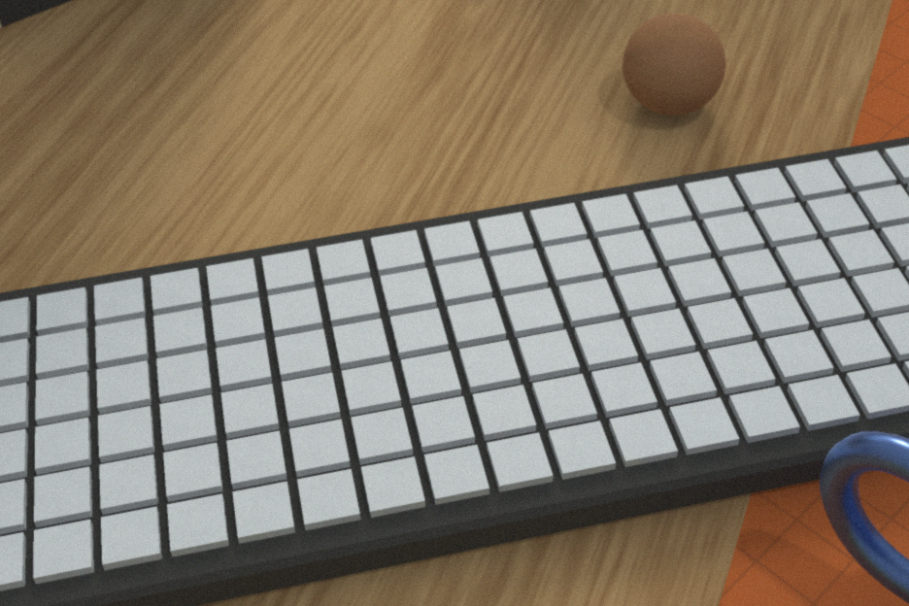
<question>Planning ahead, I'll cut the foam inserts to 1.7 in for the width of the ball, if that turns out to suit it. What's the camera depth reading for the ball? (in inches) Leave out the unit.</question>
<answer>20.1</answer>
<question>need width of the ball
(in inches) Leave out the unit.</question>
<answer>1.5</answer>
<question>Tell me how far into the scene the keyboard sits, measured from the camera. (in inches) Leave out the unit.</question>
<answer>16.6</answer>
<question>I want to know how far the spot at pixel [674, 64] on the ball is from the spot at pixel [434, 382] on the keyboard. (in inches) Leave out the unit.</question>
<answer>6.6</answer>
